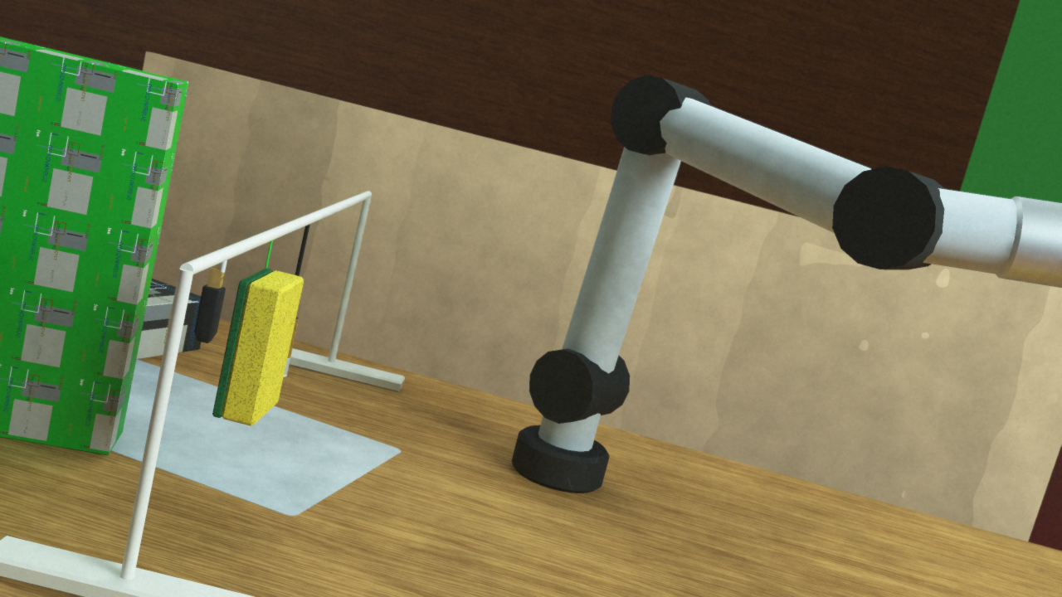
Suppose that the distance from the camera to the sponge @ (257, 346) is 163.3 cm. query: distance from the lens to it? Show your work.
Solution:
Depth = 163.3 cm (from the question)
Answer: 163.3 cm
